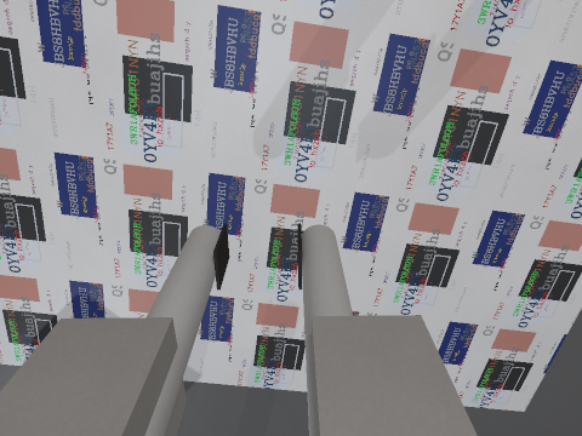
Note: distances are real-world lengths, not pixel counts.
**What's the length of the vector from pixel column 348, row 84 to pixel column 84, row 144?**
9.4 cm

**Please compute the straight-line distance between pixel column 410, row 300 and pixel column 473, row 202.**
4.9 cm

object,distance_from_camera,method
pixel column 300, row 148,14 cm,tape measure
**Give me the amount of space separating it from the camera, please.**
14 cm

